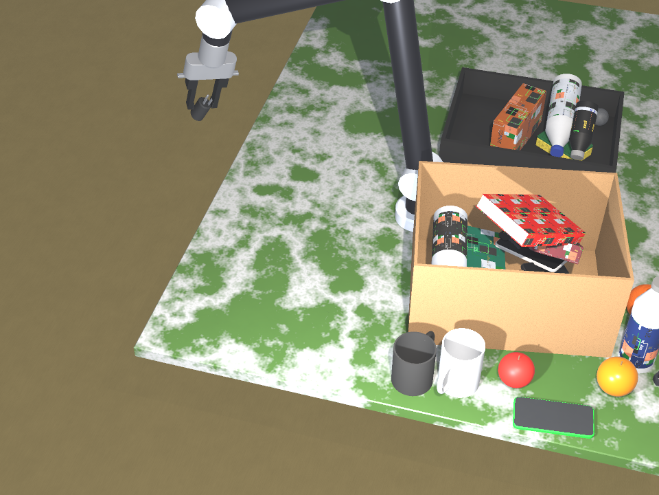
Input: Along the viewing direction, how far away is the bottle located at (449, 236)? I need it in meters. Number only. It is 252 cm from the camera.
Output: 2.52
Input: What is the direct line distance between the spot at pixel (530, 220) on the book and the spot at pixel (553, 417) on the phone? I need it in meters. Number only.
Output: 0.45
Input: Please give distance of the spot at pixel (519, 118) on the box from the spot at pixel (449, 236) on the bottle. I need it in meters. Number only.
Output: 0.6
